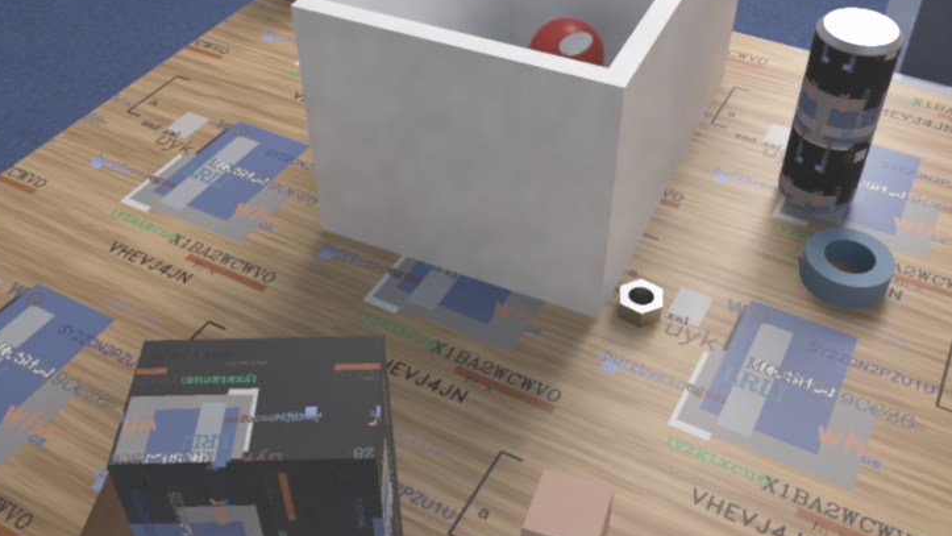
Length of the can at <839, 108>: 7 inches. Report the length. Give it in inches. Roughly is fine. 7 inches
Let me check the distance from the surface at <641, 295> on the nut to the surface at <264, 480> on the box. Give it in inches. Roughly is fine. about 17 inches
